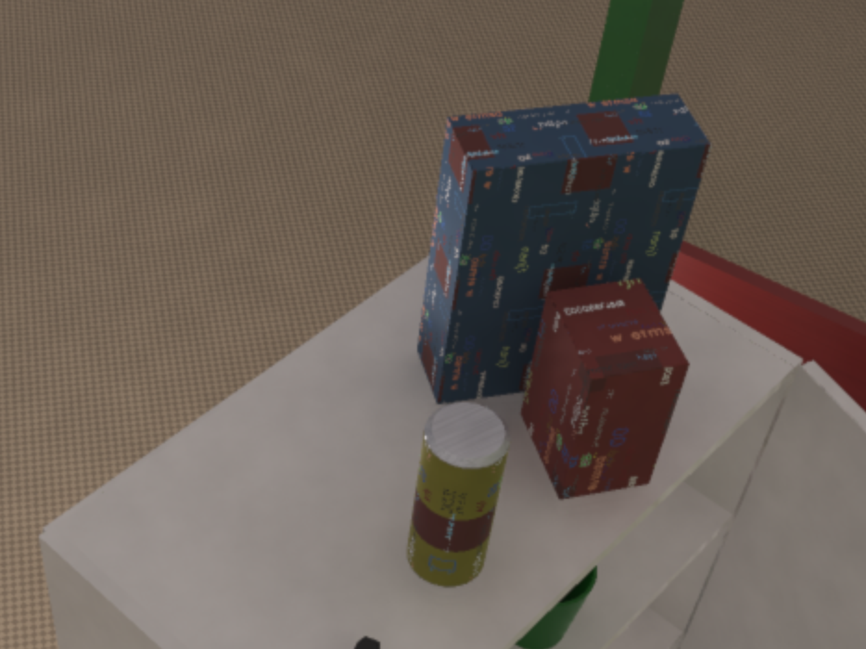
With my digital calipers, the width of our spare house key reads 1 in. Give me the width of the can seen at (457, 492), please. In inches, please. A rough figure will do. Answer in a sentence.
The physical width of the can seen at (457, 492) comes out to 2 in.
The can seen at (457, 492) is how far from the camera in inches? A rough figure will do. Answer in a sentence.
The can seen at (457, 492) sits 34 in from the camera.
